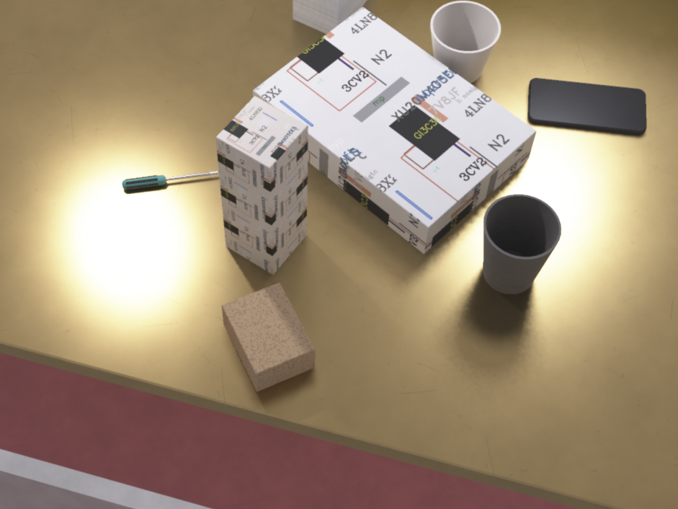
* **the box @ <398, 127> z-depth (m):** 1.4
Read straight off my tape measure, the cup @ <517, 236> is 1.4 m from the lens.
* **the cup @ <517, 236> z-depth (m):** 1.4
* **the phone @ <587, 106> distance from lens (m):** 1.5
